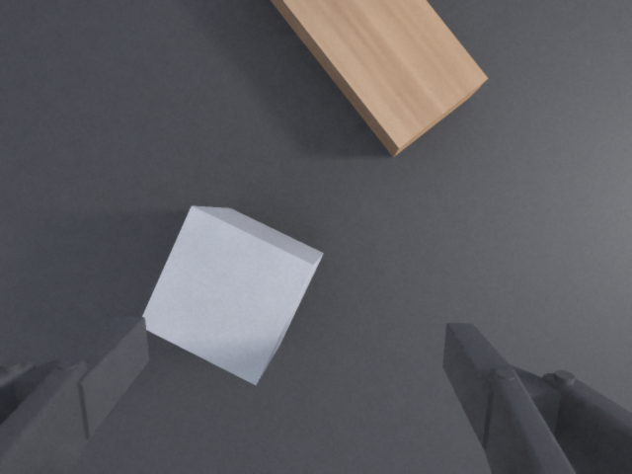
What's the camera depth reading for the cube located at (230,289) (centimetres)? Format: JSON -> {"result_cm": 17}
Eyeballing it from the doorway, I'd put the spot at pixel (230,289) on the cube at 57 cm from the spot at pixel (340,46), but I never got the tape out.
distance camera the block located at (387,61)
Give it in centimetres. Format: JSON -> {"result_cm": 18.4}
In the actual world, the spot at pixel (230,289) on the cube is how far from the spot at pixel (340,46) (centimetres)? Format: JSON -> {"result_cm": 11.2}
